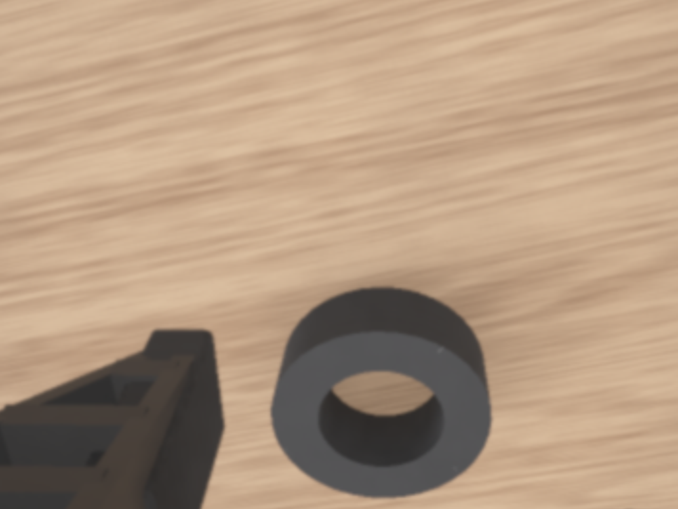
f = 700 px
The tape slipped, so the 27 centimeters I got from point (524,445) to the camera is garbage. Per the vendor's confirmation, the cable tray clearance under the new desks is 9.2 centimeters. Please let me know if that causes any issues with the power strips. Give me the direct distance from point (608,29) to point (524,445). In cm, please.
12.1 centimetres
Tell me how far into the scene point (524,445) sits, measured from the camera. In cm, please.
20.5 centimetres
